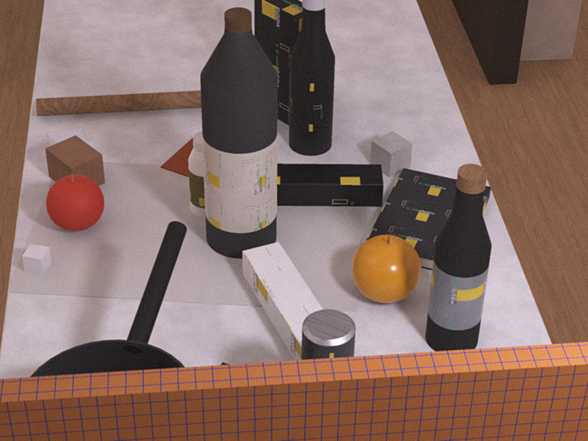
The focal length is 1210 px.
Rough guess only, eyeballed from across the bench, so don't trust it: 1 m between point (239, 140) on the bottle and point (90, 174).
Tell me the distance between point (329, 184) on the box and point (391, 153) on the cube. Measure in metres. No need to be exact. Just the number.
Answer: 0.1
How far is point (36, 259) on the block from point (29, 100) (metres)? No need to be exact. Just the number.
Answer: 1.8
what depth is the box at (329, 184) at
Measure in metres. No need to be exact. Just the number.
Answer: 1.6
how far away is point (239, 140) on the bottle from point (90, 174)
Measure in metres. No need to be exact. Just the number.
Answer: 0.3
